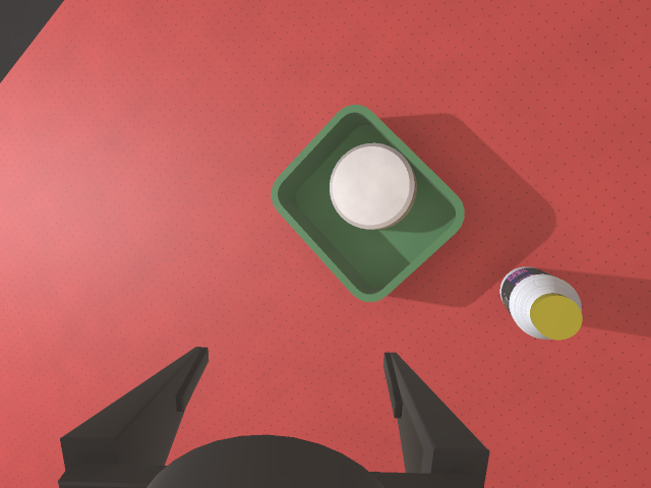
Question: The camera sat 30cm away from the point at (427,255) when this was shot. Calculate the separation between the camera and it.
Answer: 30cm

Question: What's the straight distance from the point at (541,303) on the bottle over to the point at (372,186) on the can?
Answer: 14.5cm

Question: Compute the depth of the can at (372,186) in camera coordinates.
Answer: 32.2cm

